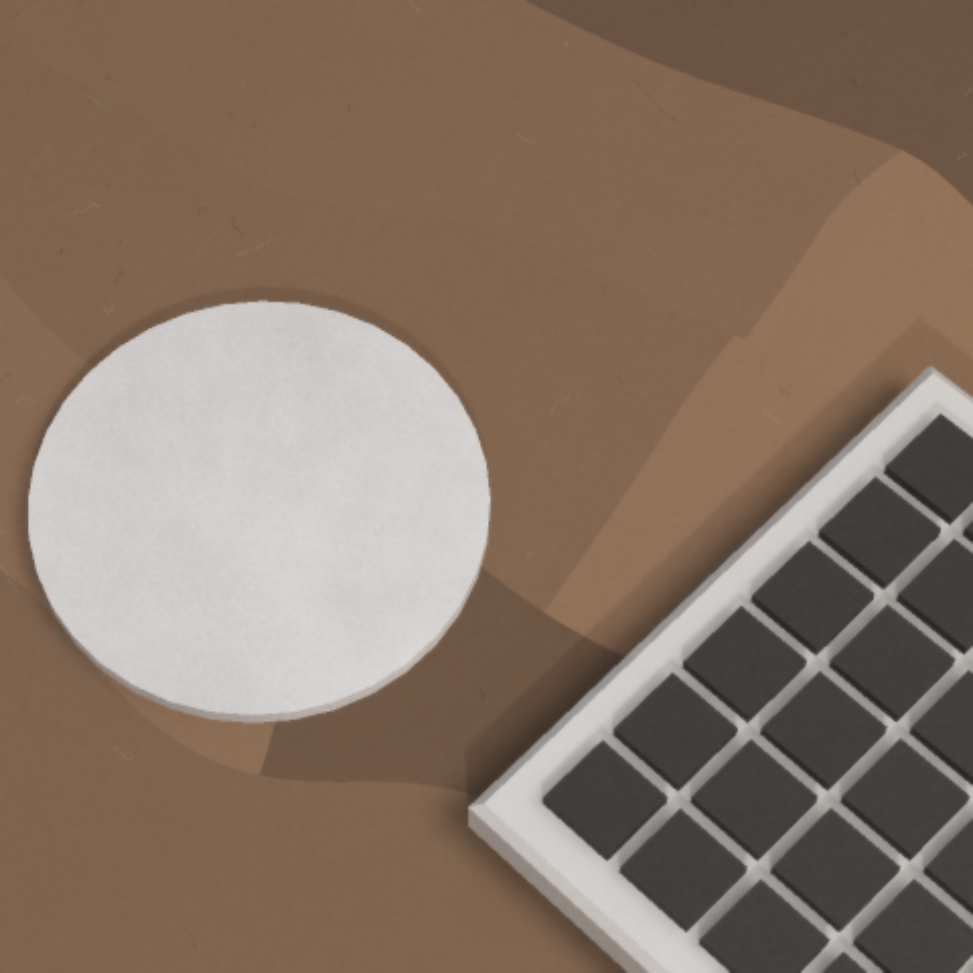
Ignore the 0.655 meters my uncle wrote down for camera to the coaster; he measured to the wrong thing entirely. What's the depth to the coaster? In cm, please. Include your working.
True size ≈ 9.2 cm
Endpoints: (29, 512), (489, 512)
Apparent size = 489 − 29 = 460 px
Focal length ≈ 2820 px
Depth = focal length × true size ÷ apparent size = 2820 × 9.2 ÷ 460 = 56.4 cm
